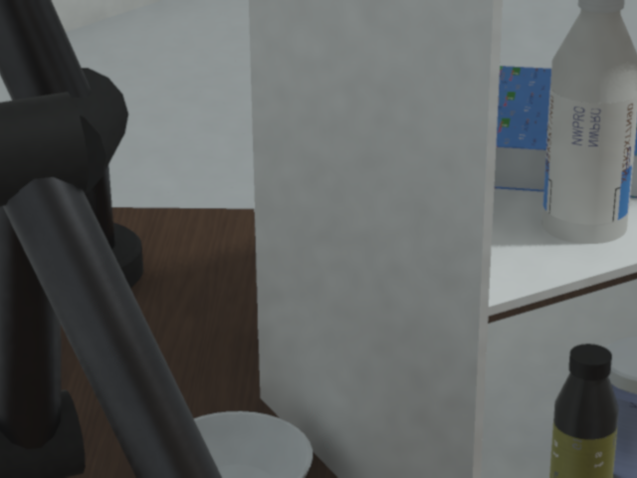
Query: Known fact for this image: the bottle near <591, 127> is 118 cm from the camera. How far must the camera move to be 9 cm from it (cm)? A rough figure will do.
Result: That would be 109 cm.
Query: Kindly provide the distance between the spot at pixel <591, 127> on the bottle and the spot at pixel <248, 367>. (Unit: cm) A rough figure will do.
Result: Straight line: 54 cm.
